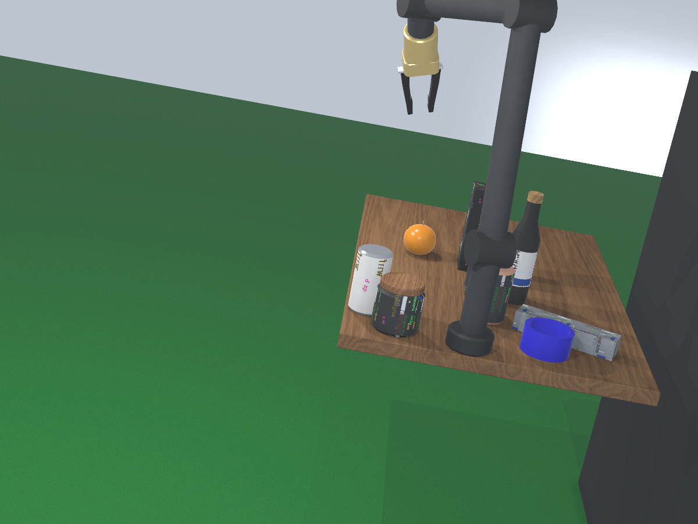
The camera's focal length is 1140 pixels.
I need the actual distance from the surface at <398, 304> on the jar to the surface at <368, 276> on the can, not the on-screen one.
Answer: 0.1 m
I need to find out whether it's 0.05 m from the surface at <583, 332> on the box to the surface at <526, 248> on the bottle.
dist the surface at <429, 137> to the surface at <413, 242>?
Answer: It's about 4.25 m.
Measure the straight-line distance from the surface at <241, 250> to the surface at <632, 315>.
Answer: It comes to 1.89 m.
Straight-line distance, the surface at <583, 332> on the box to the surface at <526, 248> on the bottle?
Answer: Approximately 0.23 m.
